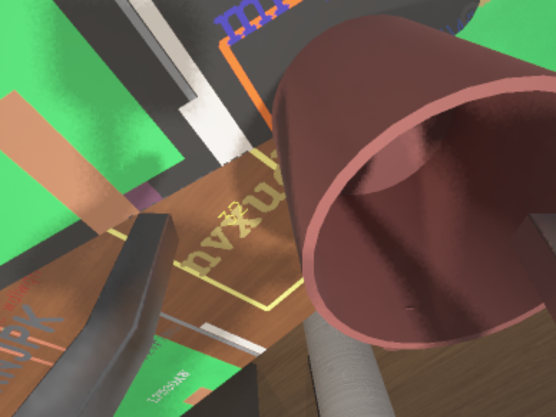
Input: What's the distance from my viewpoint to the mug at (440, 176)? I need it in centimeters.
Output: 17 centimeters
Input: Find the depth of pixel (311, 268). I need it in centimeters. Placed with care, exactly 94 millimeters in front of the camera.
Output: 9.4 centimeters
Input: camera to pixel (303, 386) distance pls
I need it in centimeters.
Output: 183.7 centimeters
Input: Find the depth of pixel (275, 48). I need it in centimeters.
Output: 14.5 centimeters
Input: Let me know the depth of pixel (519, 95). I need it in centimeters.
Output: 11.3 centimeters
